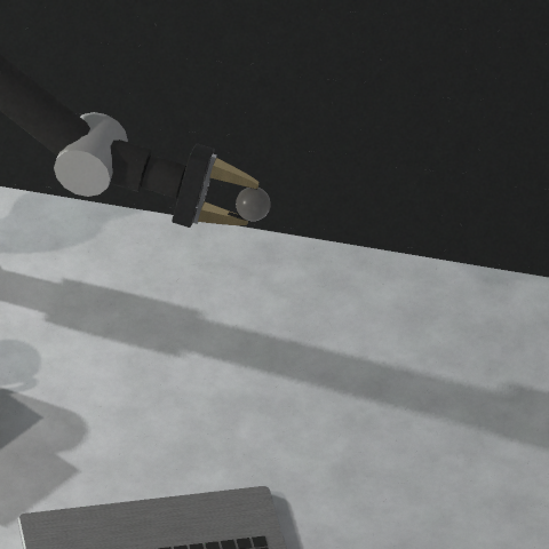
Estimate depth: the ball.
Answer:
It's roughly 12 ft from the lens.
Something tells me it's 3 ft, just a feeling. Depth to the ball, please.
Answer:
I'd say 12 ft.
